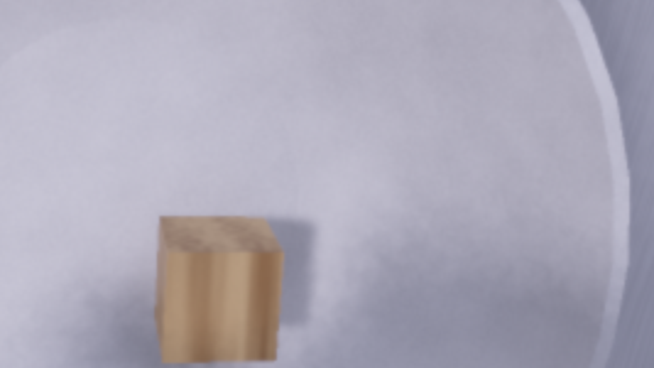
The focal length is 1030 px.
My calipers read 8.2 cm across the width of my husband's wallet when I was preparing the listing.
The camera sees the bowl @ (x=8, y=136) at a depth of 20.9 cm.
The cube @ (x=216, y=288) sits 20.4 cm from the camera.
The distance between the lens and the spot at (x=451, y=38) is 20 cm.
